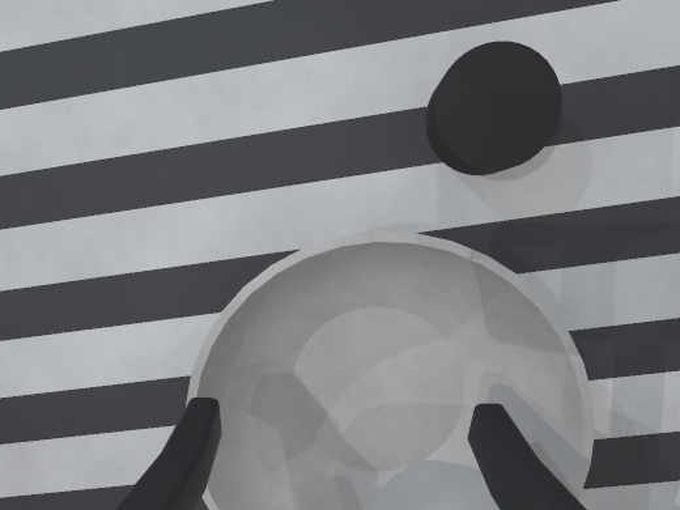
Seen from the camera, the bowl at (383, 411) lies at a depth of 6.3 in.
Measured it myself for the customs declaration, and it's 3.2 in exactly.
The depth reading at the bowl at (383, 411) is 3.2 in.
